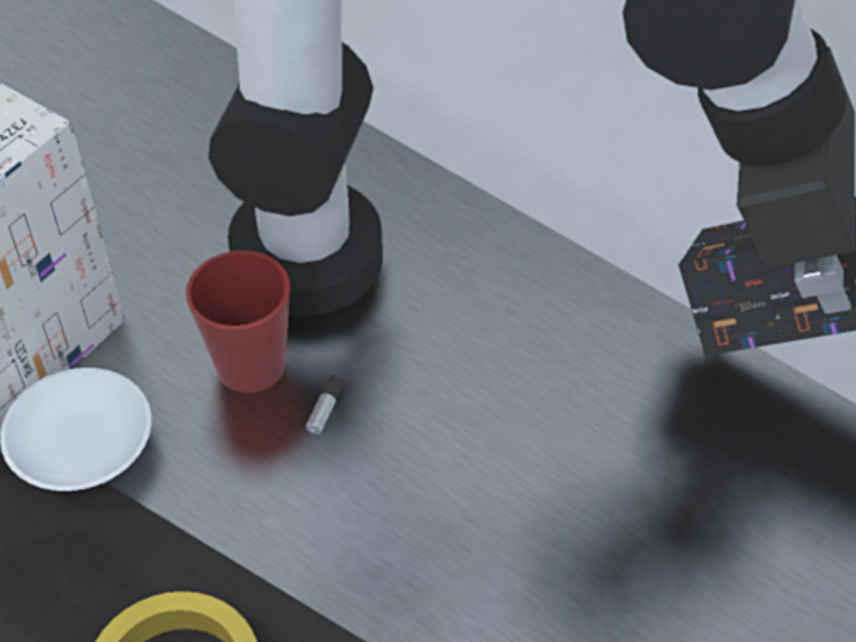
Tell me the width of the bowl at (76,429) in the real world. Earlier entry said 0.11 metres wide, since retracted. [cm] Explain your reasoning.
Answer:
Depth ~ 94.9 cm
Endpoints: (7, 463), (143, 395)
Span in the image = sqrt((143 - 7)**2 + (463 - 395)**2) = 152 px
Focal length ~ 1460 px
Real span = depth * span in the image / focal length = 94.9 * 152 / 1460 = 9.9 cm
